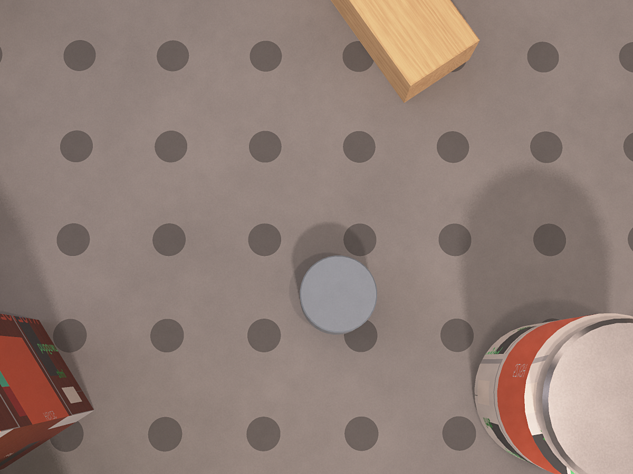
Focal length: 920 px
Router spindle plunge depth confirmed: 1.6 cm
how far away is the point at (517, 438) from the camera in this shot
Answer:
43 cm
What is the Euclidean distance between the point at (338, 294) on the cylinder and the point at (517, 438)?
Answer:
12 cm
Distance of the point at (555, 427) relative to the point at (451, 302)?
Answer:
16 cm
